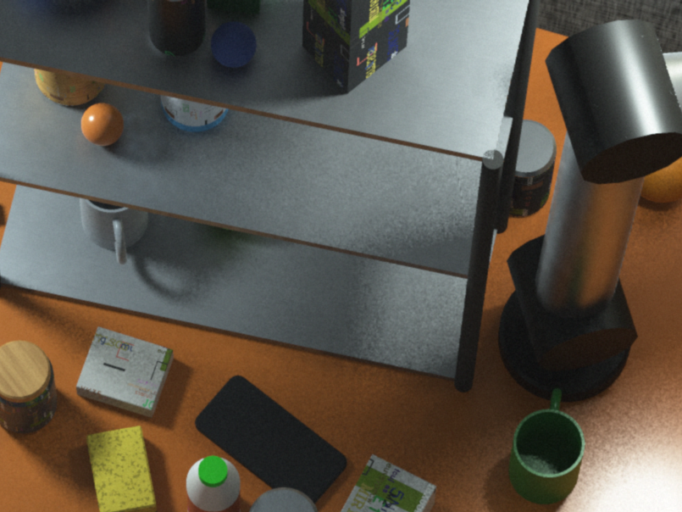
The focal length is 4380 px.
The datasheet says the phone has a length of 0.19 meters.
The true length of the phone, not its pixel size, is 0.19 meters.
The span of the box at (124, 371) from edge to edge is 0.11 meters.
